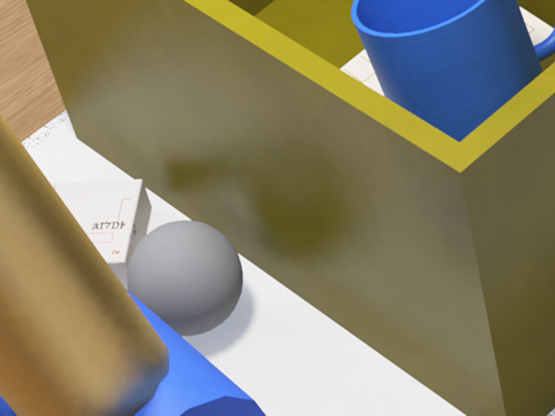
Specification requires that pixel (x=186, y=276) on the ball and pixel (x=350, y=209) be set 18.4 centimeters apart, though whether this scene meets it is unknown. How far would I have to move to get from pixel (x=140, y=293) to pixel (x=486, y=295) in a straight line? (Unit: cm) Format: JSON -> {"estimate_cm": 23.6}
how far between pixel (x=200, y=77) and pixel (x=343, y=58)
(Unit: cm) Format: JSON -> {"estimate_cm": 23.4}
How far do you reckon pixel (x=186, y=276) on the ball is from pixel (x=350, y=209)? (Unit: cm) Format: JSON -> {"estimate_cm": 12.8}
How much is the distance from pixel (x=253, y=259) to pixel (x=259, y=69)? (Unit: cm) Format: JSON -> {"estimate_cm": 20.5}
